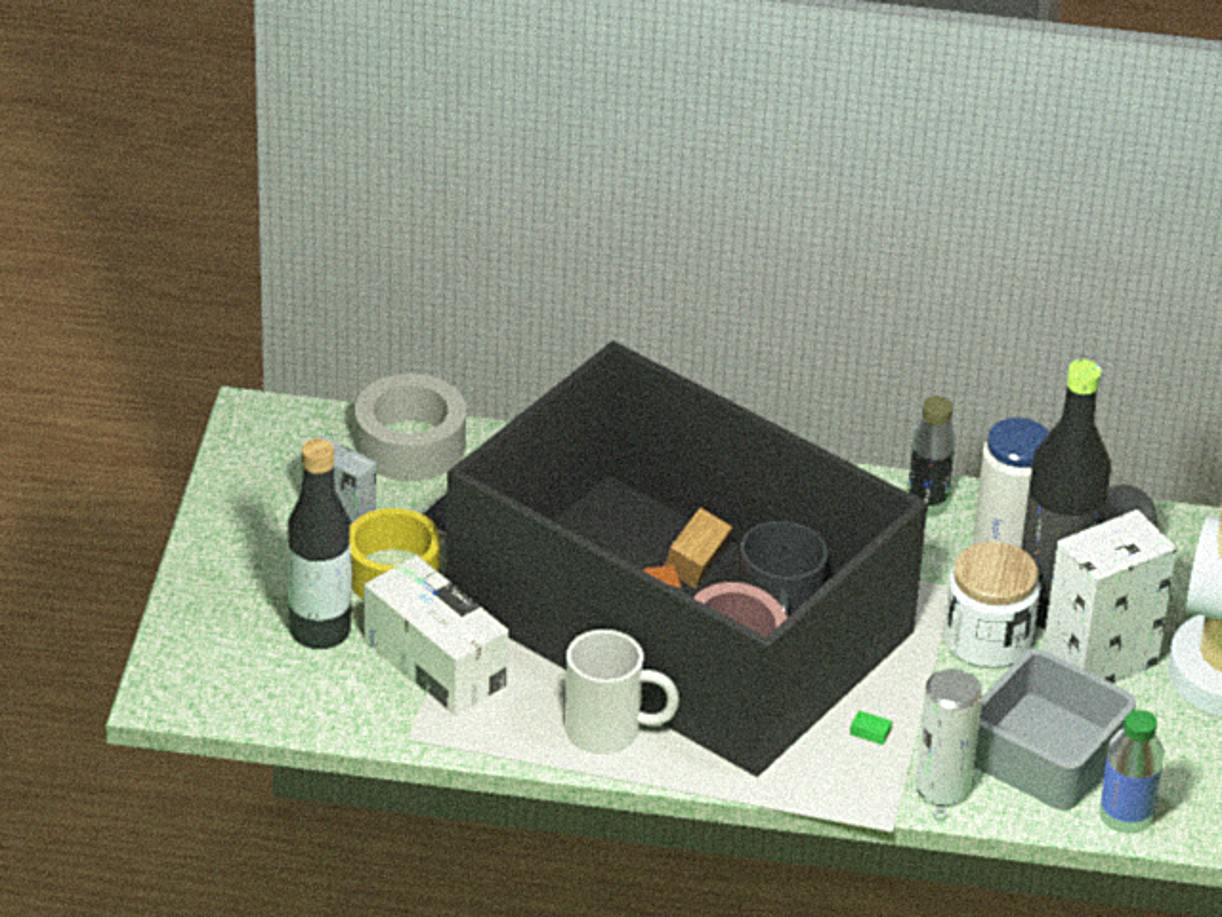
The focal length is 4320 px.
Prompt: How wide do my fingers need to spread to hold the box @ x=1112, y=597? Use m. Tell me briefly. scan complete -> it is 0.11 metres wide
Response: From what you told me, 0.11 metres.

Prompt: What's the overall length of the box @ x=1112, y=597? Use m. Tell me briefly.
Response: 0.16 metres end to end.

